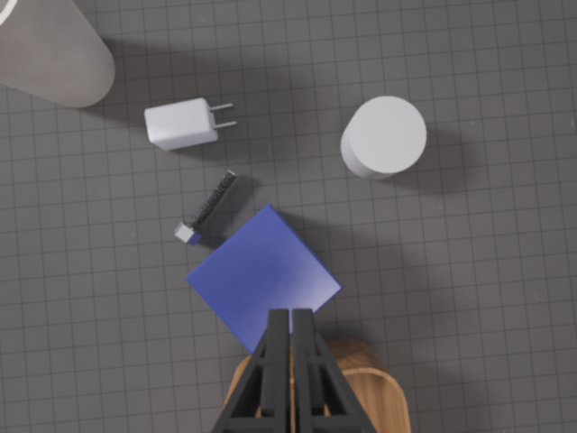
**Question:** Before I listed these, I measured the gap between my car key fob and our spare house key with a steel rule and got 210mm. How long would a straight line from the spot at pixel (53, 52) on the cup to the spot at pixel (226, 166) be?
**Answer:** Around 114mm.

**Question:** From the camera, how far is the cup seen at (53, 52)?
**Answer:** Around 170mm.

